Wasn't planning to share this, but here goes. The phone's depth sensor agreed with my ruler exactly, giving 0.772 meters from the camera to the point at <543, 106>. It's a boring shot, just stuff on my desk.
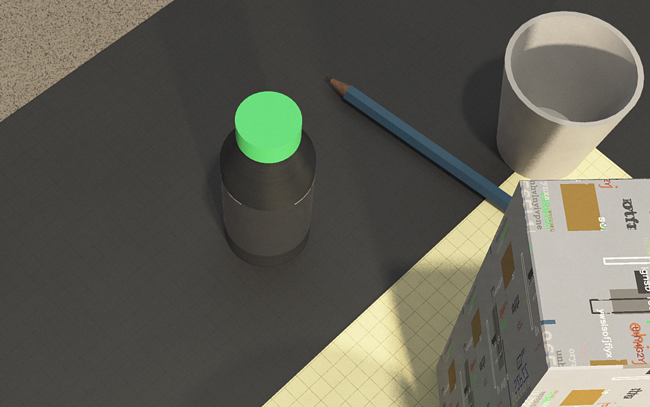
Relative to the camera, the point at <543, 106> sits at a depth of 0.772 meters.
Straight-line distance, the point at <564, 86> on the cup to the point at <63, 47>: 1.258 meters.
